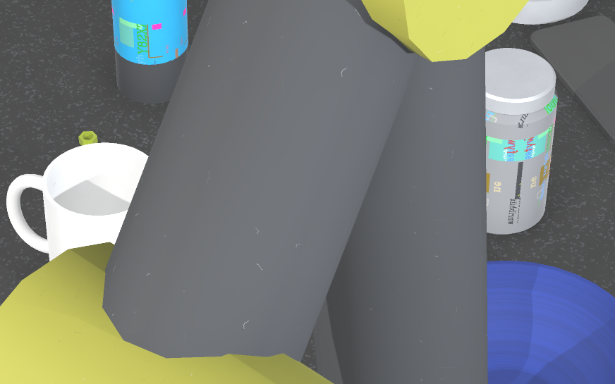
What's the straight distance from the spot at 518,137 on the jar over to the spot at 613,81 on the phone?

23.1 centimetres

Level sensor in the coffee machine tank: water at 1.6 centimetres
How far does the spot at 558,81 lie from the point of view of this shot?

167.4 centimetres

